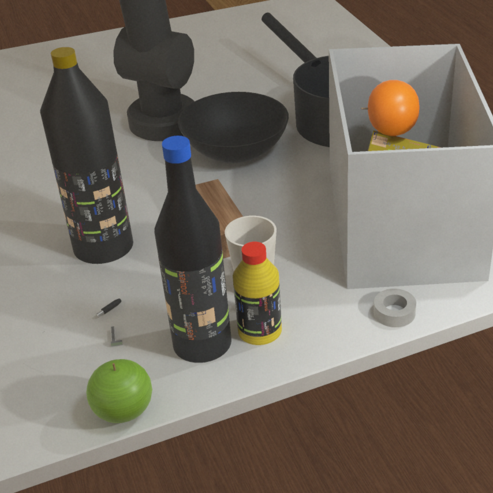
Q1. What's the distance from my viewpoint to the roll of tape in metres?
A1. 1.149 m

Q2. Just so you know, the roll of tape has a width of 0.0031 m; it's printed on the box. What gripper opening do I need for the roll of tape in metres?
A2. 0.0031 m can't be right. It looks like about 0.056 m.

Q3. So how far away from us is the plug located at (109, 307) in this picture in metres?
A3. 1.183 m

